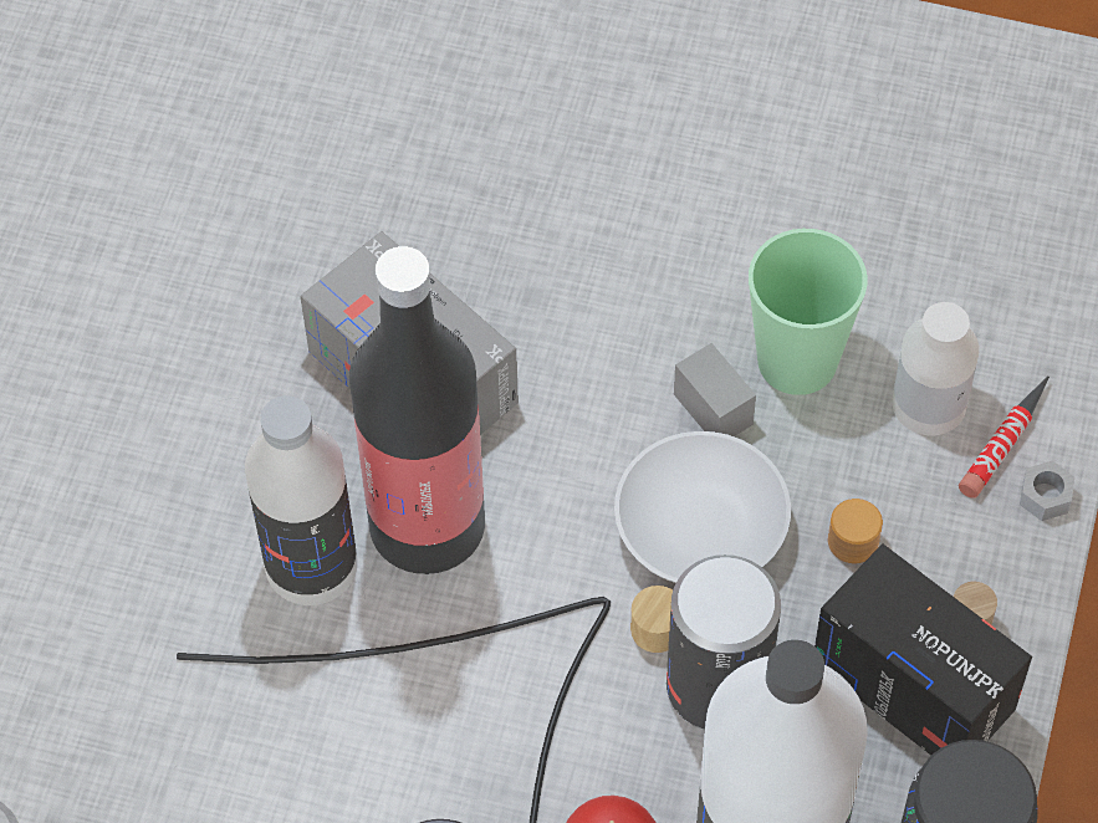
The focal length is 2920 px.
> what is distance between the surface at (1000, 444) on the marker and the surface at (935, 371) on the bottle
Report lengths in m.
About 0.08 meters, straight-line.
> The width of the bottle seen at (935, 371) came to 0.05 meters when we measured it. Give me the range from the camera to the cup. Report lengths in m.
Depth: 2.03 meters.
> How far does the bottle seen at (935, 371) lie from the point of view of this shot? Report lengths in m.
1.96 meters from the camera.
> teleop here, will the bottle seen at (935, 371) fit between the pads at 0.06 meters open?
Yes.
